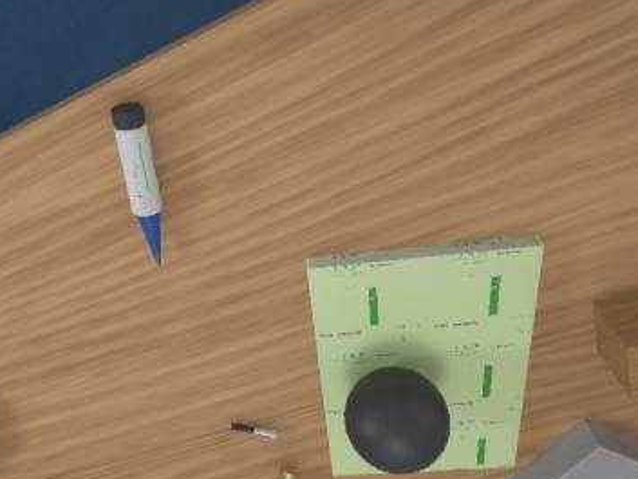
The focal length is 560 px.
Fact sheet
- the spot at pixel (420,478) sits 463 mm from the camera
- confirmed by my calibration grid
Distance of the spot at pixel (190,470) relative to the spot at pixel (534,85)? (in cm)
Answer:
37.2 cm.
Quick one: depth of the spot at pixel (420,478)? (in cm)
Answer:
46.3 cm.
